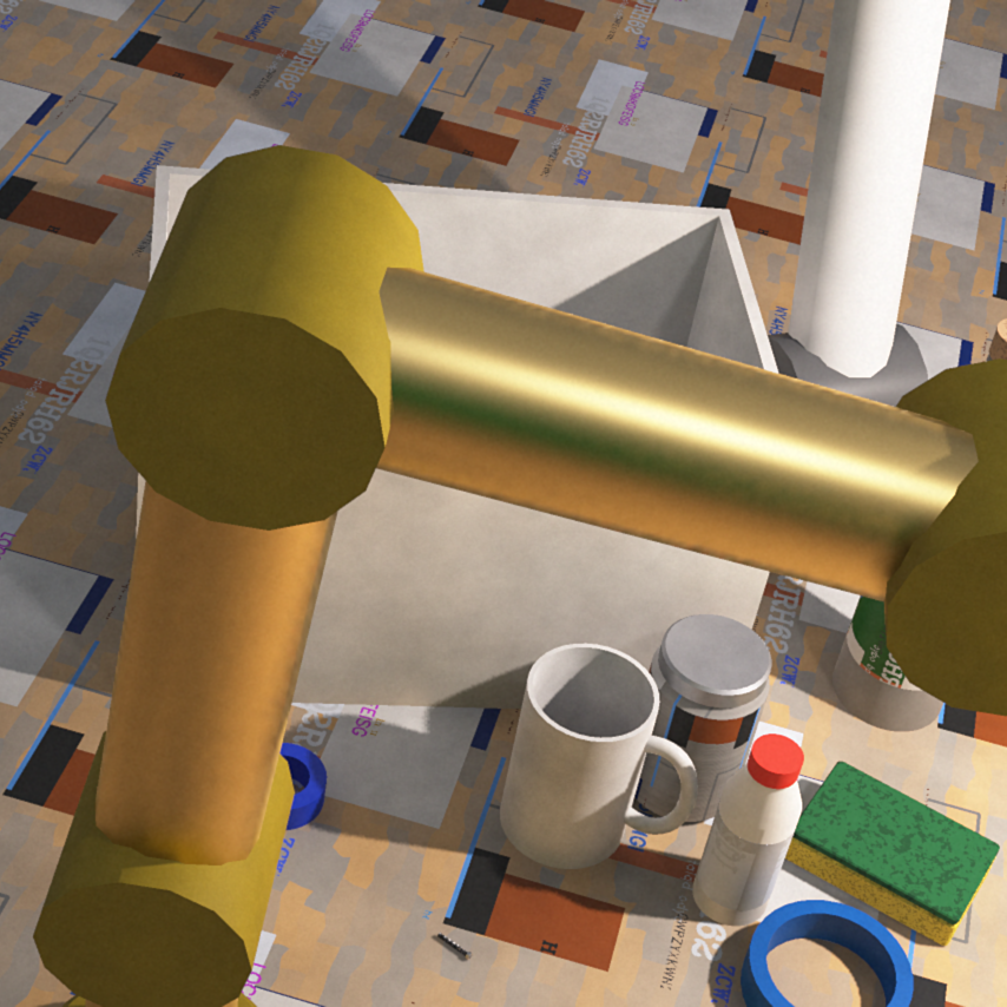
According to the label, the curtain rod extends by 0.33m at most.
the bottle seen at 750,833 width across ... 0.044m
